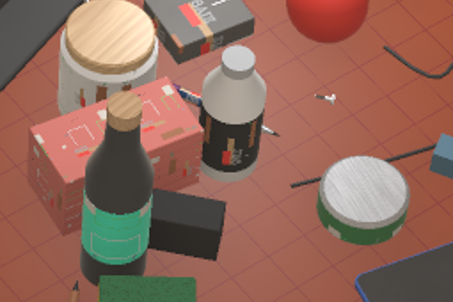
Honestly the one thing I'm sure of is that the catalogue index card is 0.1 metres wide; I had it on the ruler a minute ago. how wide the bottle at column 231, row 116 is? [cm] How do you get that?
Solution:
Distance ≈ 267.2 cm
Endpoints: (201, 109), (261, 117)
Size in the image = √((261 − 201)² + (117 − 109)²) = 61 px
Focal length ≈ 2920 px
Actual size = distance × size in the image / focal length = 267.2 × 61 / 2920 = 5.6 cm
